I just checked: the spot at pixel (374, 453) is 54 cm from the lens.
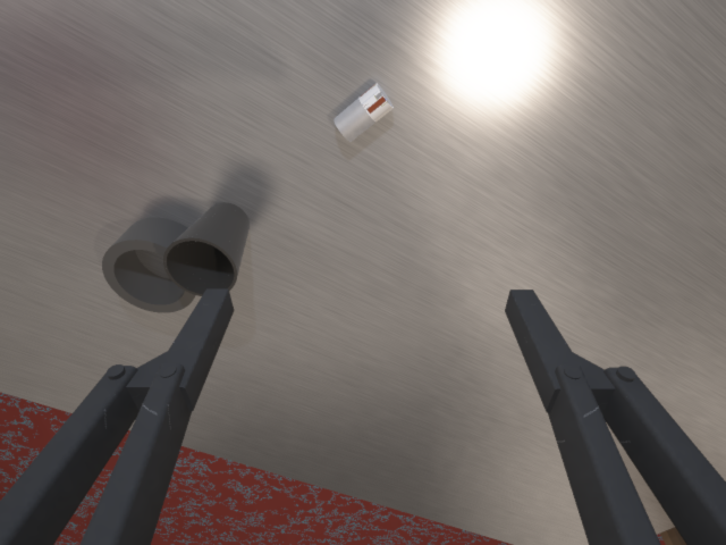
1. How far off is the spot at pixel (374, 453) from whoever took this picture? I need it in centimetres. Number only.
54
